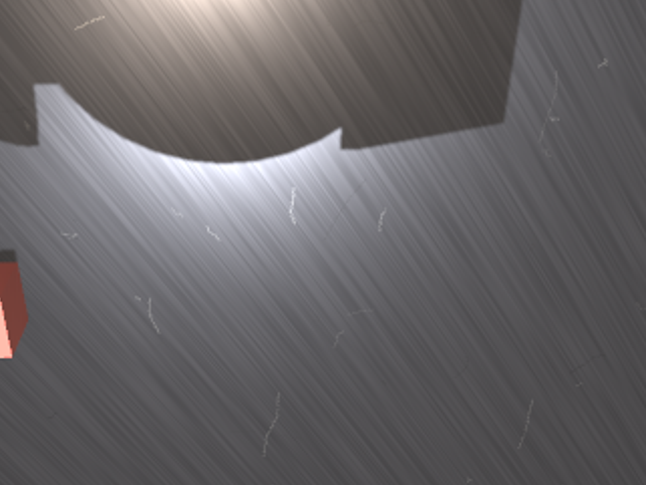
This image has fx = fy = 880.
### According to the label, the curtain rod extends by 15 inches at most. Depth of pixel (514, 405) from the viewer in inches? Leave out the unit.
10

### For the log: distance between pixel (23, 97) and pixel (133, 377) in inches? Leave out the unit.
3

